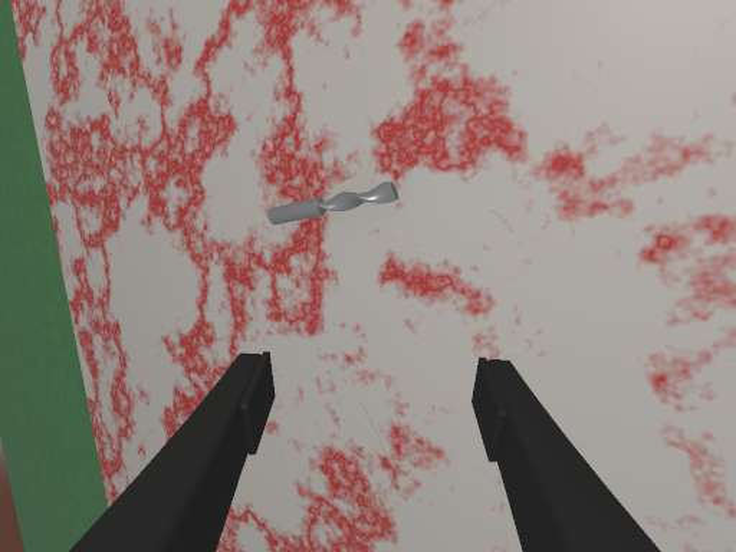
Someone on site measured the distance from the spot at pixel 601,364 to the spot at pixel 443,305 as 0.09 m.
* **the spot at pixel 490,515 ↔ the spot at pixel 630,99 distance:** 0.25 m.
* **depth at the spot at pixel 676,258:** 0.18 m.
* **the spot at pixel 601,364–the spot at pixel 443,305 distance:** 0.09 m.
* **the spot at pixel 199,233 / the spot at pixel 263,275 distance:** 0.08 m.
